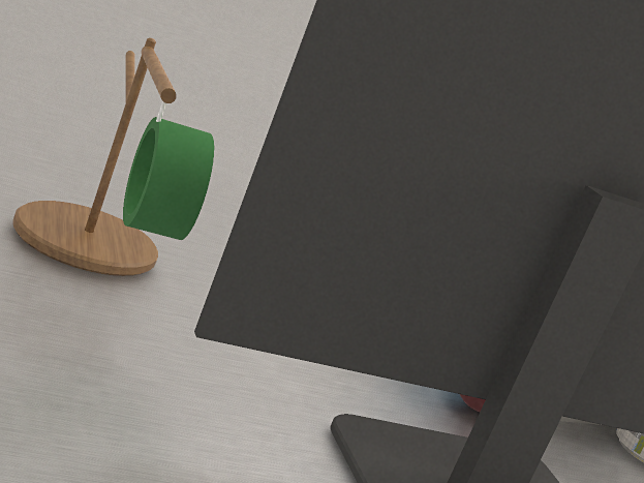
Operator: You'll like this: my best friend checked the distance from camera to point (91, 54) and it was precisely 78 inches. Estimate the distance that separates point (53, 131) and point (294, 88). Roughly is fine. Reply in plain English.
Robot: Straight line: 31 inches.
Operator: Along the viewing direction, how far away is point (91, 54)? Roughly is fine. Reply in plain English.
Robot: 78 inches from the camera.
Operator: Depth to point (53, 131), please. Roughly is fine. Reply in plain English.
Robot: 56 inches from the camera.
